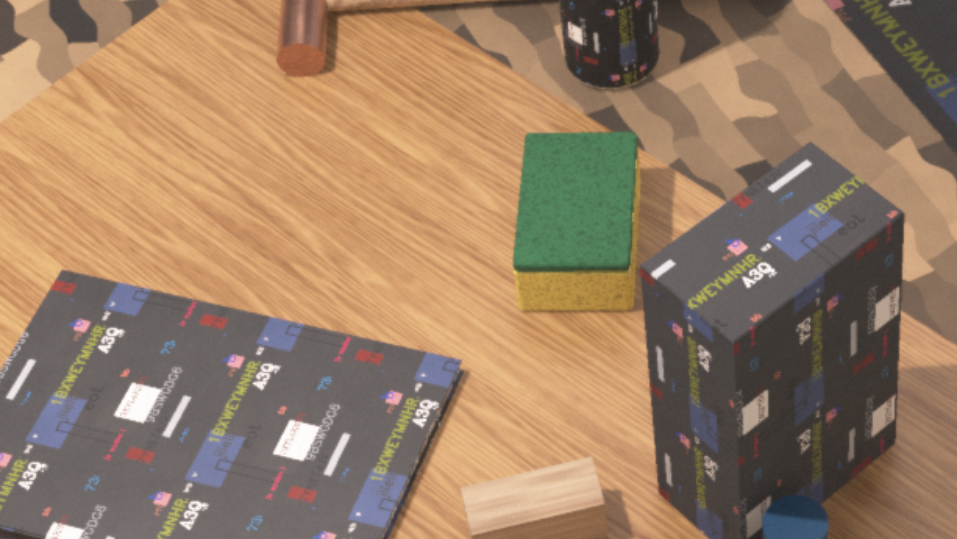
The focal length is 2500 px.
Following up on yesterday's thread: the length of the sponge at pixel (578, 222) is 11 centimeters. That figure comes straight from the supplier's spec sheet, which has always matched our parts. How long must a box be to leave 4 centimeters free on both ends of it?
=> 19 centimeters.
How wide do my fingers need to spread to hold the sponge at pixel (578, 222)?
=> ~7 centimeters.
